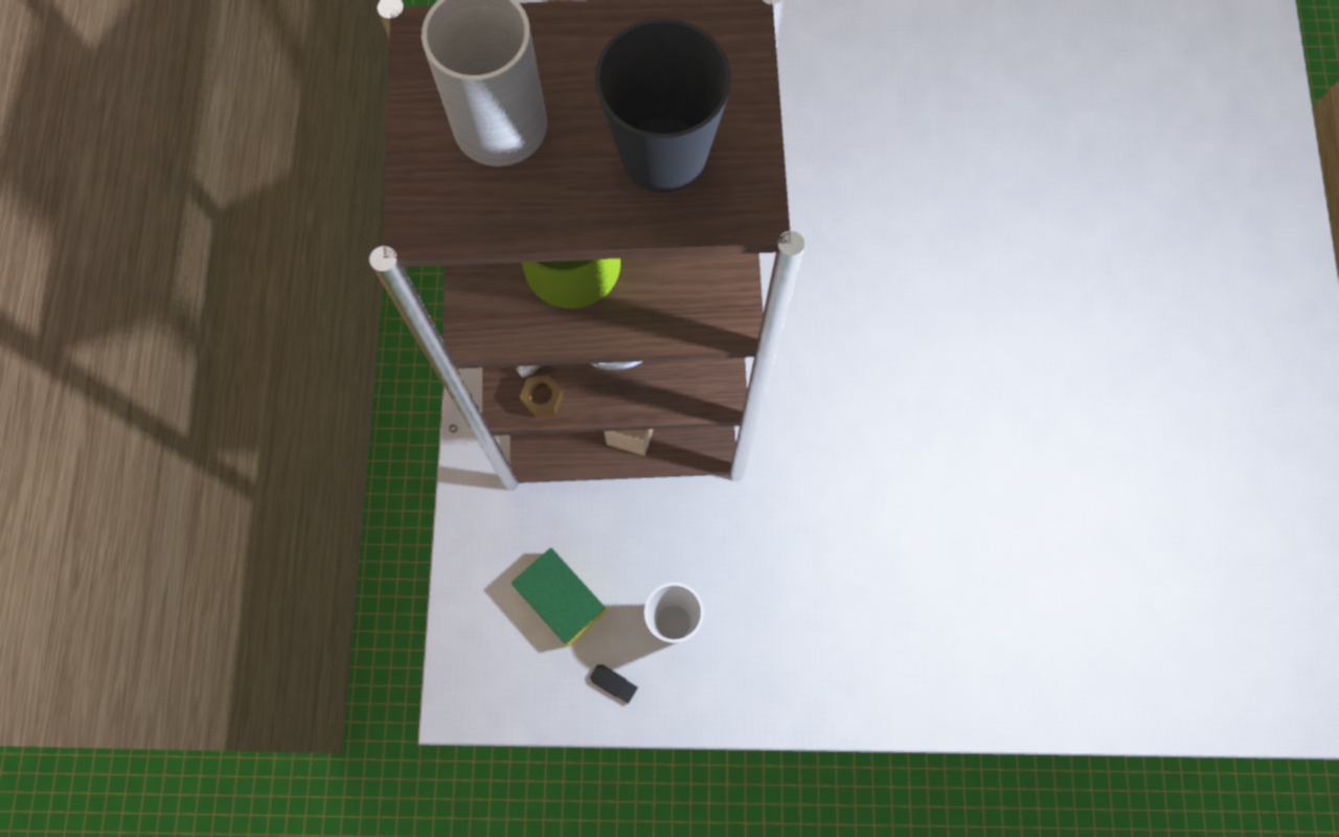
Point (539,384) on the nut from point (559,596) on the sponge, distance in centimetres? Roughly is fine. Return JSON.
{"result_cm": 29}

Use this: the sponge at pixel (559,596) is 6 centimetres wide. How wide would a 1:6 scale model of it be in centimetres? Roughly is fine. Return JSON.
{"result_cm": 1}

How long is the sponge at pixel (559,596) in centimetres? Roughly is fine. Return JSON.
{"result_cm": 10}

